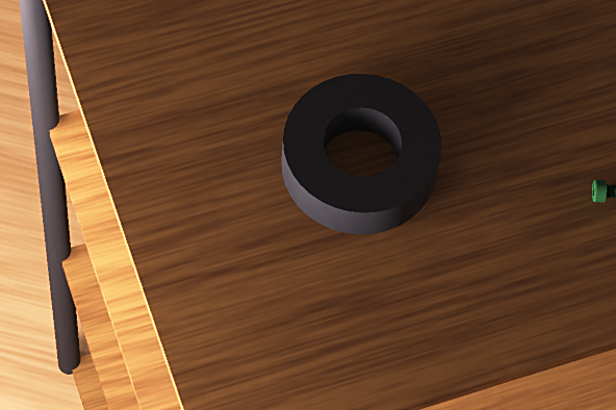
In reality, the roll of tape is 0.064 m wide.
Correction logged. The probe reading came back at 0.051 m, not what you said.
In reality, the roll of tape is 0.051 m wide.
